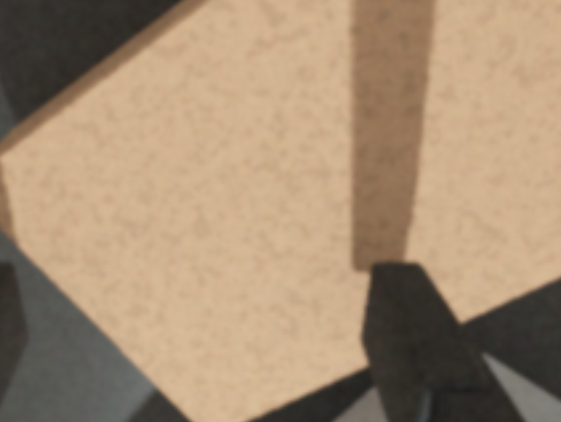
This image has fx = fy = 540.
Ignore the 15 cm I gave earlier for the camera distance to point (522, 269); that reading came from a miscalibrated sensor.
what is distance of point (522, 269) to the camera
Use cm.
roughly 11.8 centimetres

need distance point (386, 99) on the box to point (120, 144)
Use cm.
roughly 4.8 centimetres

